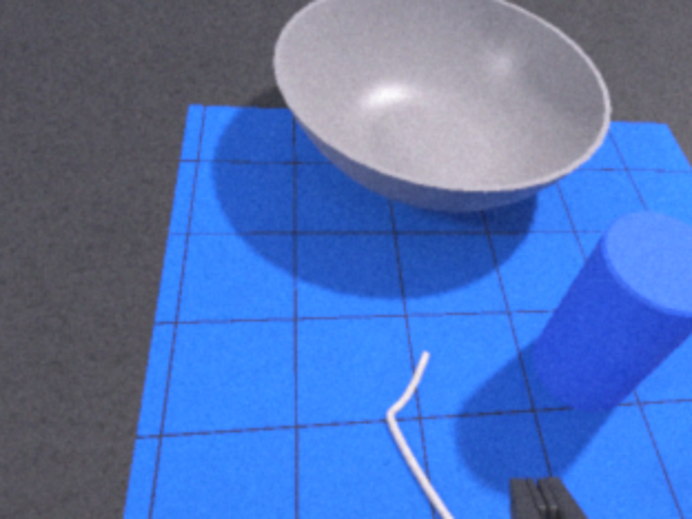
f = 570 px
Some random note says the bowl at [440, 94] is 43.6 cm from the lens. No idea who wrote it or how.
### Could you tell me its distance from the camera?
37.4 cm

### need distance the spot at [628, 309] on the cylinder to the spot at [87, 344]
22.1 cm

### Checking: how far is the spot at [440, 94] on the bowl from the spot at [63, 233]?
23.3 cm

